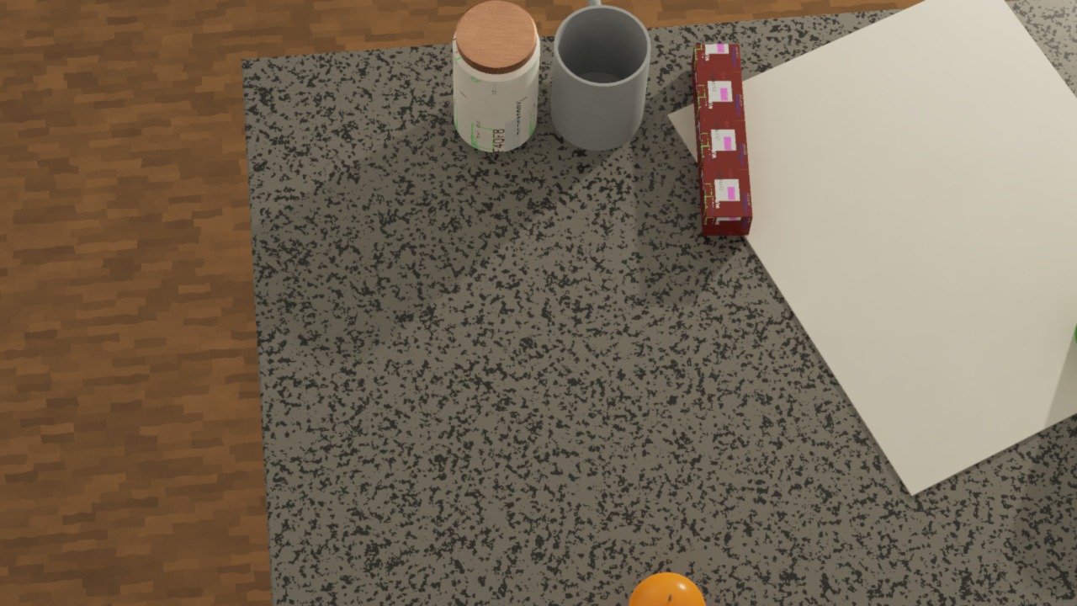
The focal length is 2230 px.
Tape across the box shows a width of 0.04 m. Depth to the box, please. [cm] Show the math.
Physical span ≈ 4.0 cm, as given
Endpoints: (696, 141), (745, 138)
Span in pixels = √((745 - 696)² + (141 - 138)²) = 49 px
Distance = focal length · physical span / span in pixels = 2230 · 4.0 / 49 = 182.0 cm
